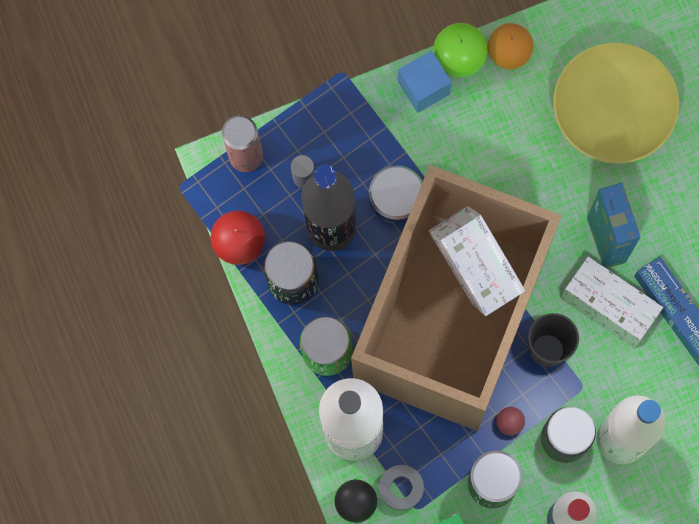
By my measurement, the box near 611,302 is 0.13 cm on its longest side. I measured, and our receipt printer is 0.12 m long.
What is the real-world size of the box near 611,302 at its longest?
I think there's been a mix-up: it looks like 0.13 m, not 0.13 cm.
